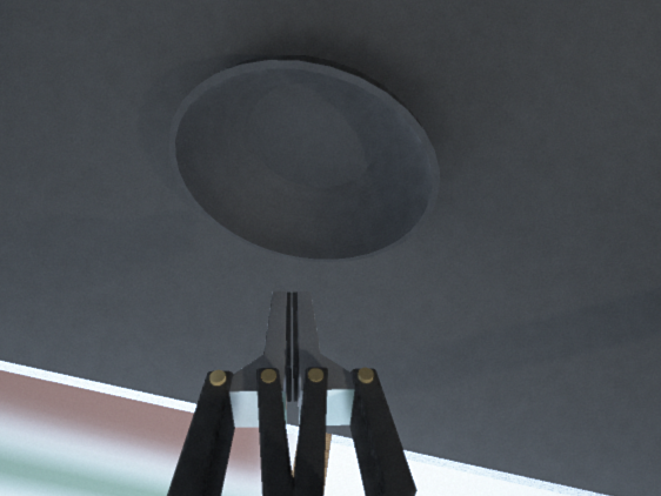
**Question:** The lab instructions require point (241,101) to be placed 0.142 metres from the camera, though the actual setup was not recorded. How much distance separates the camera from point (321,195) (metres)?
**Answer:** That's 0.23 metres.

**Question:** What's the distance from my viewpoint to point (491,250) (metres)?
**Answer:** Close to 0.26 metres.

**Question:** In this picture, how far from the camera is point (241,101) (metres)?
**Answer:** 0.184 metres or so.

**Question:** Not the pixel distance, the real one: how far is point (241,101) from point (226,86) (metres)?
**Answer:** Approximately 0.018 metres.

